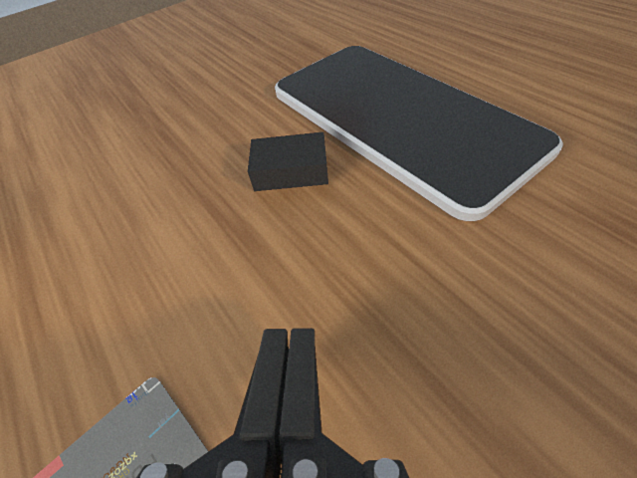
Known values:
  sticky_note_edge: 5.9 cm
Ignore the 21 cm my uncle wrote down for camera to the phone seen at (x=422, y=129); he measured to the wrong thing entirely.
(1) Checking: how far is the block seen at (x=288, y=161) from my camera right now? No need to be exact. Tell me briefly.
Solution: Somewhere near 17 cm.
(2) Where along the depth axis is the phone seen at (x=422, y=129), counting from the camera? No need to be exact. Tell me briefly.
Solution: About 19 cm.
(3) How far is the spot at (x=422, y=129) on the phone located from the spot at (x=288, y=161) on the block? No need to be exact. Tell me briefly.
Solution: Somewhere around 7 cm.
